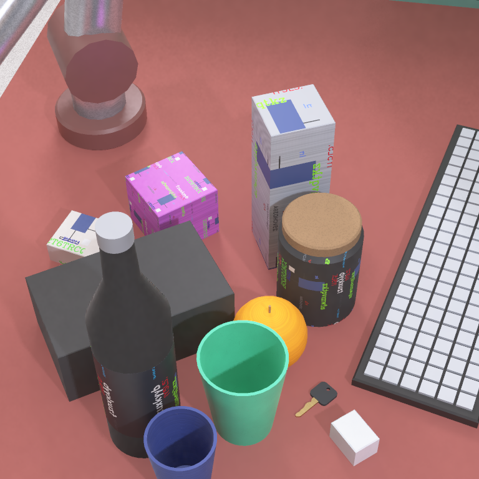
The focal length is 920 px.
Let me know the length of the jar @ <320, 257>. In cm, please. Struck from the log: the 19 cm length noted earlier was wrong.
14.8 cm.

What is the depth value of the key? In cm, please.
95.1 cm.

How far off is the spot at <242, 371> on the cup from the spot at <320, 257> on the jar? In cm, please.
14 cm.

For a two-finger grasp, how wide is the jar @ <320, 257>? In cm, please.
8.5 cm.

